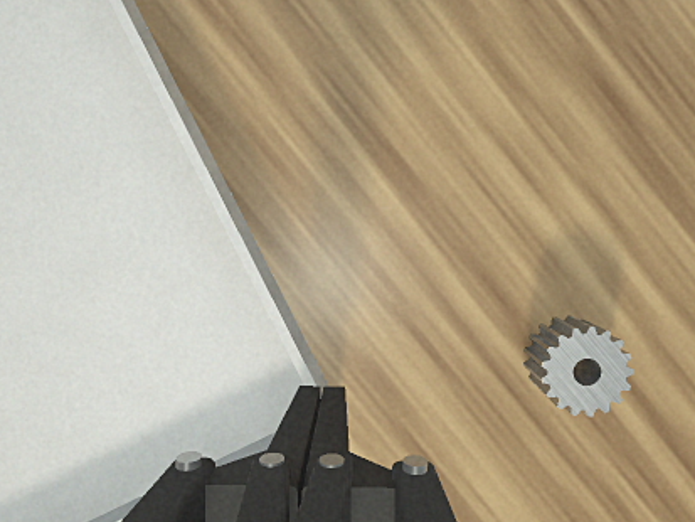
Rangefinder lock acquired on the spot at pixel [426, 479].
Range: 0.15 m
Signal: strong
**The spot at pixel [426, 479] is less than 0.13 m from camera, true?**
Nope

